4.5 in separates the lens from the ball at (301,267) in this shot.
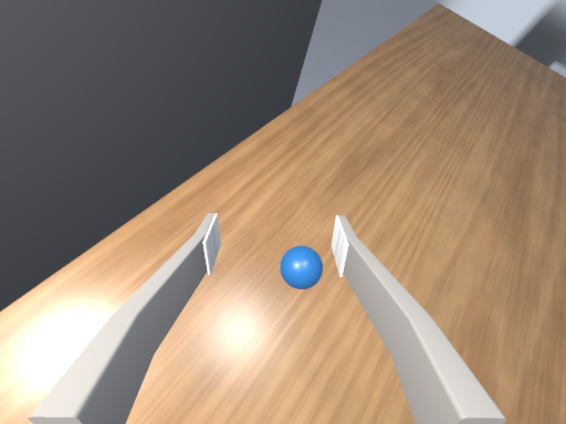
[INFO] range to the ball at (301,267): 4.5 in
